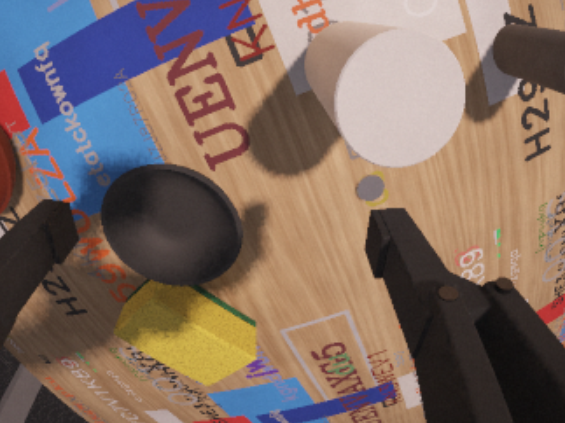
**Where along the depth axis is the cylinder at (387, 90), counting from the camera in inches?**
4.3 inches

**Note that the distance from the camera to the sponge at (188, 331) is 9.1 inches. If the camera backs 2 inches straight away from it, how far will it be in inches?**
11.1 inches

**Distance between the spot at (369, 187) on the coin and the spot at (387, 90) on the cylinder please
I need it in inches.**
4.7 inches

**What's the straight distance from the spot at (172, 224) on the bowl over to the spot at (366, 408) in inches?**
12.1 inches

